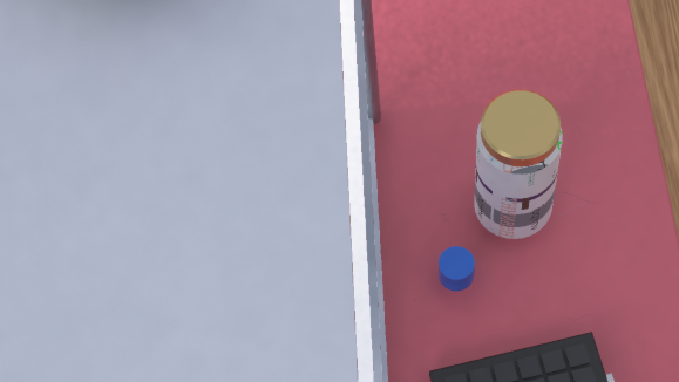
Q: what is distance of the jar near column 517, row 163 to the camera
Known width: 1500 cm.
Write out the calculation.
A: 1500 cm can't be right, so I'll go by the picture.
True span ≈ 6.0 cm
Edge pixels: (477, 162), (557, 166)
Span in the image = √((557 - 477)² + (166 - 162)²) = 80 px
Focal length ≈ 1460 px
Distance = focal length · true span / span in the image = 1460 · 6.0 / 80 = 109.5 cm
